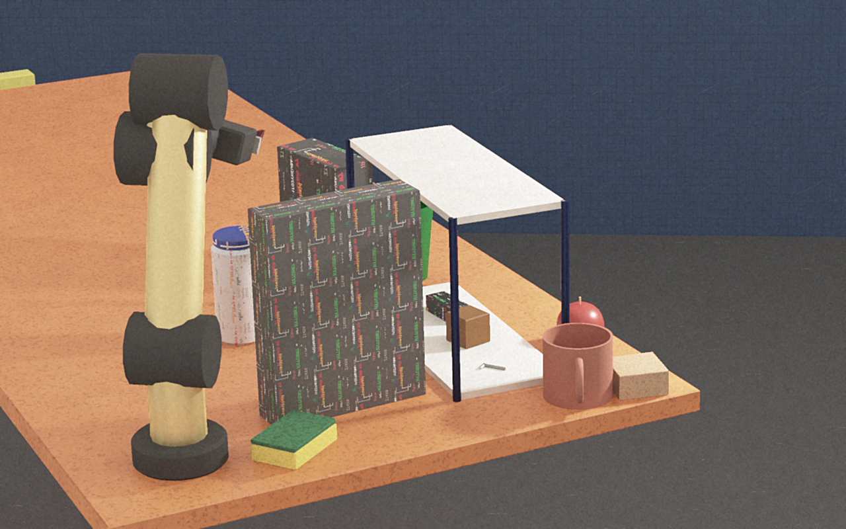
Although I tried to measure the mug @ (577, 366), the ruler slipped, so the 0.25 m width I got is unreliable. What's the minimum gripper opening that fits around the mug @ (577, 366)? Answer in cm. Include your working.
Depth: about 267.8 cm
Opposite edges: (542, 366), (612, 366)
Size in the image = 612 - 542 = 70 px
Focal length: about 2140 px
True size = depth * size in the image / focal length = 267.8 * 70 / 2140 = 8.8 cm
